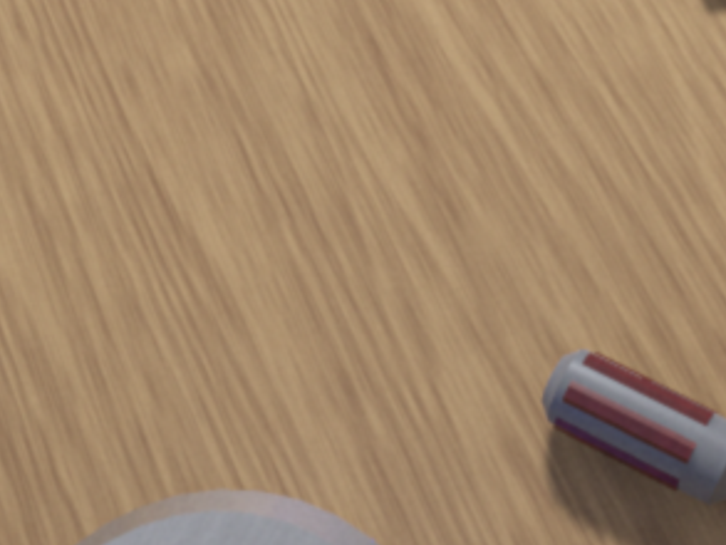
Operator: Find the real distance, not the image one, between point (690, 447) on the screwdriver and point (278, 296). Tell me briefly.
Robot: Somewhere around 10.3cm.
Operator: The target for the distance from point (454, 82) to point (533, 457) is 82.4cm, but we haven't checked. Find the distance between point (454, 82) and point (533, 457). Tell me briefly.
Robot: My estimate is 9.7cm.
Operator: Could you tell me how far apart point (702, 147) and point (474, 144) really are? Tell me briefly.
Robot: About 5.4cm, straight-line.
